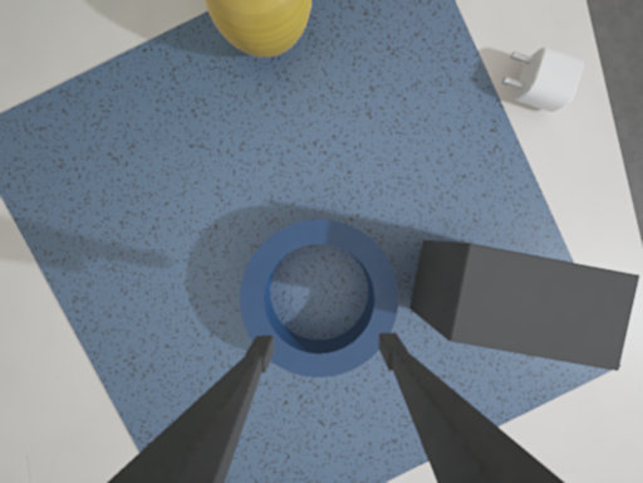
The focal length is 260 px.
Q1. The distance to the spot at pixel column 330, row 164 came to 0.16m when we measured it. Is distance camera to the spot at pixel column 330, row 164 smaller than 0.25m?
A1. yes

